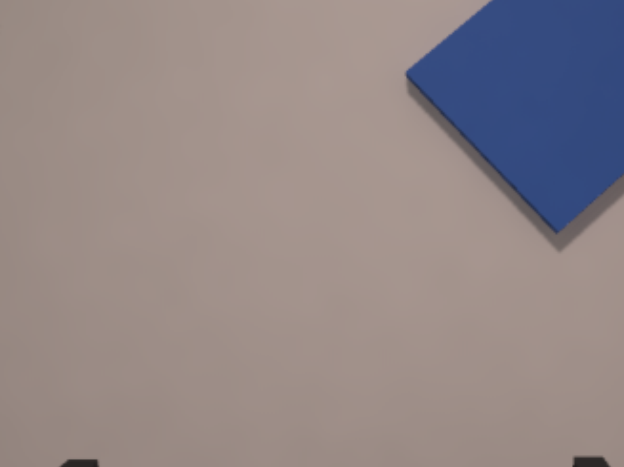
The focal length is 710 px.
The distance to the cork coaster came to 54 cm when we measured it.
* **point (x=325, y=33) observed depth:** 19 cm
